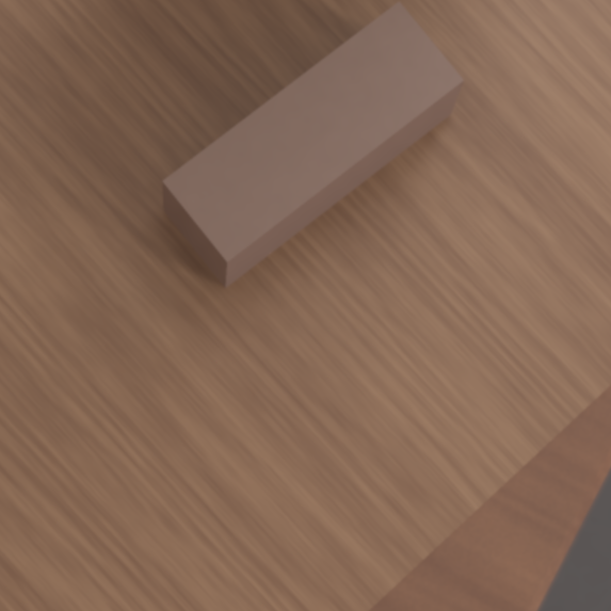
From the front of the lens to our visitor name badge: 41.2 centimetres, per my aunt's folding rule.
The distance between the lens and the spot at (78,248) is 56.4 centimetres.
